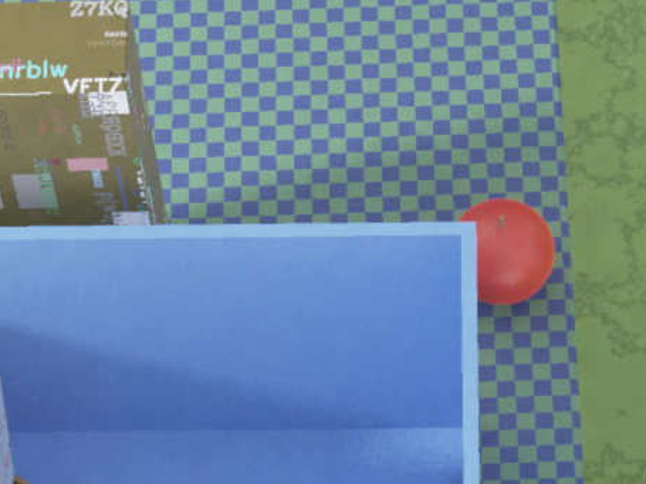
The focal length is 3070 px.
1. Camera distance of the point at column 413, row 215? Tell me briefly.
Looks like 5.9 feet.
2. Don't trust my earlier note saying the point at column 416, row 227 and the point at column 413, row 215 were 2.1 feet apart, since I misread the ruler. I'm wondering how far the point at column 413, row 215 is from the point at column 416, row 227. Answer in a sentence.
I'd say 0.9 feet.
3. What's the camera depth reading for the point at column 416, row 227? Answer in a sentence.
I'd say 5.1 feet.
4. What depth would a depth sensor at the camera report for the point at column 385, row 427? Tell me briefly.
Depth: 5.7 feet.
